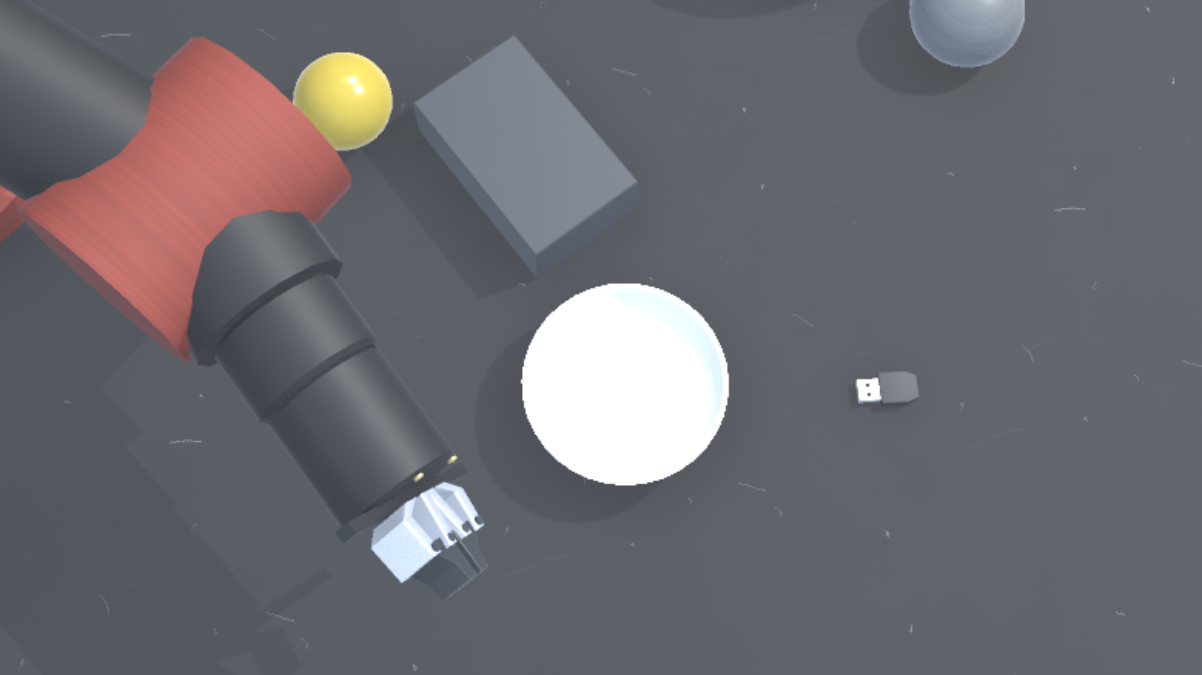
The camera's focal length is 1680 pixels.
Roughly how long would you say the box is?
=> 0.123 m
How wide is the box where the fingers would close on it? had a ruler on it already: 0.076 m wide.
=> 0.076 m
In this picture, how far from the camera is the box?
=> 0.939 m
